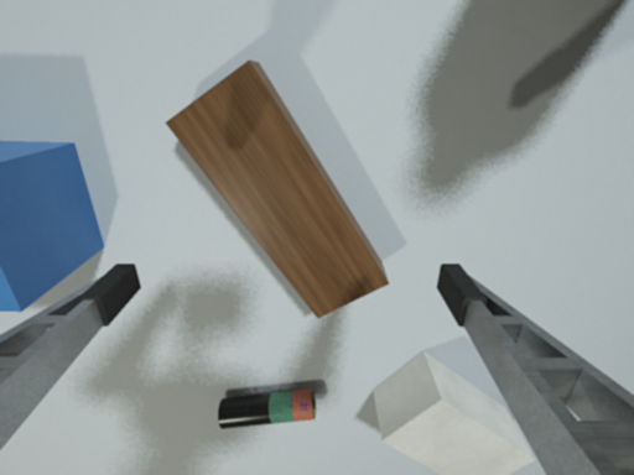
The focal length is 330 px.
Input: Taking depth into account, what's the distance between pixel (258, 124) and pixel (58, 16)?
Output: 10.5 cm.
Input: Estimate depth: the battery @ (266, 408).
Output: 23.8 cm.
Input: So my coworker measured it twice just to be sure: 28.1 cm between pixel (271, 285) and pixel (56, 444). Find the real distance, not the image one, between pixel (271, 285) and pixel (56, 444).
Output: 28.1 cm.
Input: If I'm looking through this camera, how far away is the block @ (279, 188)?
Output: 17.1 cm.
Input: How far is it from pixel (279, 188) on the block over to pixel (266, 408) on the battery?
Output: 18.3 cm.
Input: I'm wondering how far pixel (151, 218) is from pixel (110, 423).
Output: 21.6 cm.
